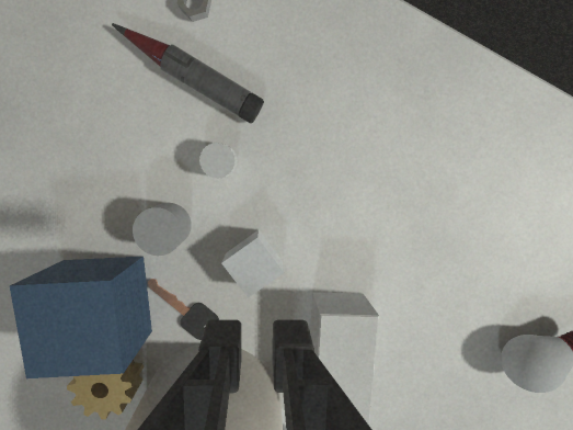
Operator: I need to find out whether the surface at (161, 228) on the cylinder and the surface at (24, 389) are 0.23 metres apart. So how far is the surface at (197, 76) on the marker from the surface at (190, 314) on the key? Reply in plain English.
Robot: The direct distance between the surface at (197, 76) on the marker and the surface at (190, 314) on the key works out to 0.144 metres.
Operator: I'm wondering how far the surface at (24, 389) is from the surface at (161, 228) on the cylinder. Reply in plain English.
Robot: The direct distance between the surface at (161, 228) on the cylinder and the surface at (24, 389) works out to 0.158 metres.
